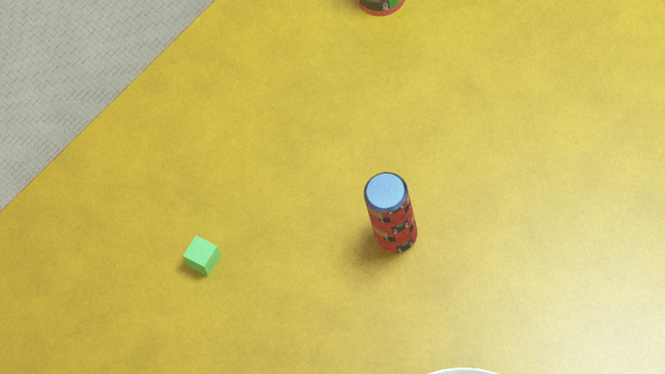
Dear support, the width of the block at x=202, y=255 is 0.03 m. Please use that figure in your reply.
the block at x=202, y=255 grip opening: 0.03 m
